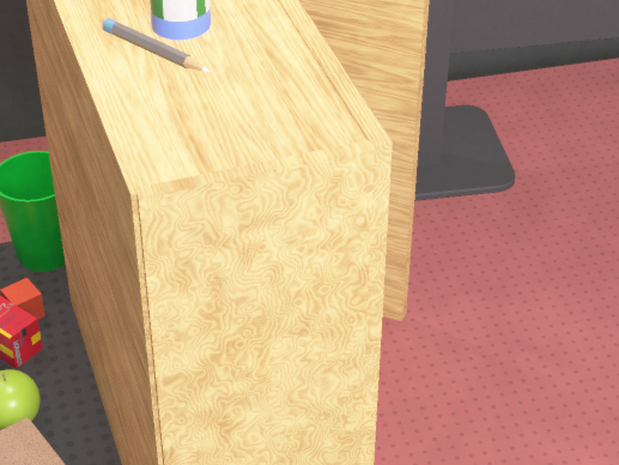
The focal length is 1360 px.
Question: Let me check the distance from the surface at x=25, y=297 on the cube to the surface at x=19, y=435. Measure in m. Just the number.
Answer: 0.191

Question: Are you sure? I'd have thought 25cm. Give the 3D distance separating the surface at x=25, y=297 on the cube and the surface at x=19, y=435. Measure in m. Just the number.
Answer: 0.191

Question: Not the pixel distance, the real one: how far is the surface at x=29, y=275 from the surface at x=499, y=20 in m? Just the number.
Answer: 0.594

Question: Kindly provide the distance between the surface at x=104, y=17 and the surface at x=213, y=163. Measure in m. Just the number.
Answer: 0.197

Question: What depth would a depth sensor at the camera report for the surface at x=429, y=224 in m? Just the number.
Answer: 1.554

